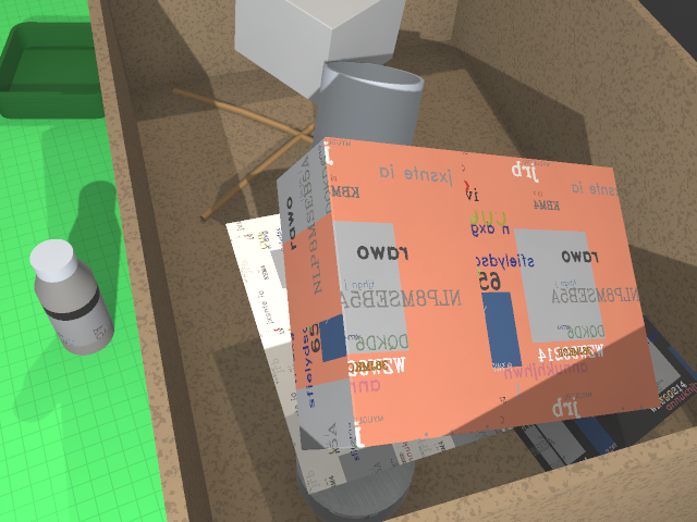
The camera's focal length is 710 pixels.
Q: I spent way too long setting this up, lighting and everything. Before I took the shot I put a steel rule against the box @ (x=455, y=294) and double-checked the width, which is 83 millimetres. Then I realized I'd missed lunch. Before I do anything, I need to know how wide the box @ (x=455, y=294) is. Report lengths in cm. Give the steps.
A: Actual size ~ 8.3 cm (from the question)
No estimate is needed, so the answer is 8.3 cm.
